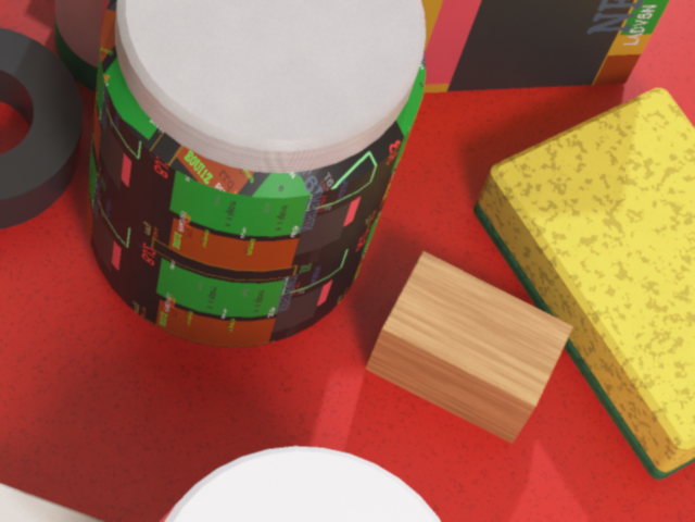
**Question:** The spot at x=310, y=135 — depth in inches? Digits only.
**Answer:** 19.4

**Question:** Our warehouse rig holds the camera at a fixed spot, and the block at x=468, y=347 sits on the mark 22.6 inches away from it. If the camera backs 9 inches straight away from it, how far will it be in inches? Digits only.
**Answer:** 31.6

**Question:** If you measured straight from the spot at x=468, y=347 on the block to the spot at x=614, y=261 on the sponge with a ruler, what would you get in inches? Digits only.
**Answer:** 2.2

